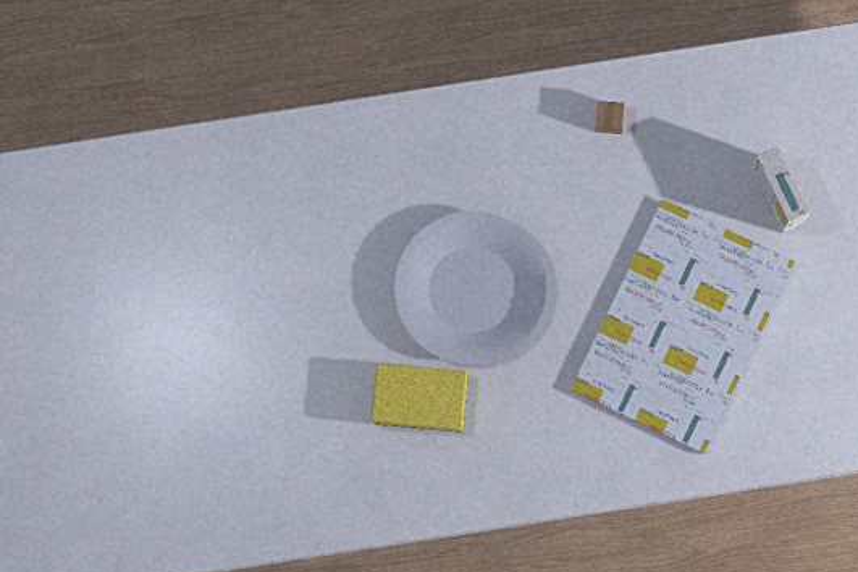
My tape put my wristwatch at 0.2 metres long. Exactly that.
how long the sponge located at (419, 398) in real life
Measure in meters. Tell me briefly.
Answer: Around 0.1 metres, longest side.
